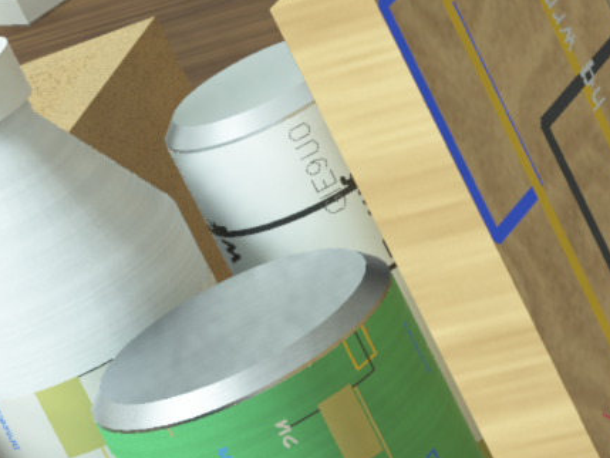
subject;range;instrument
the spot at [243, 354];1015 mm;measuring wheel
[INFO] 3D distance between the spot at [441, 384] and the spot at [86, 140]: 192 mm
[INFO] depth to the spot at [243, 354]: 1015 mm
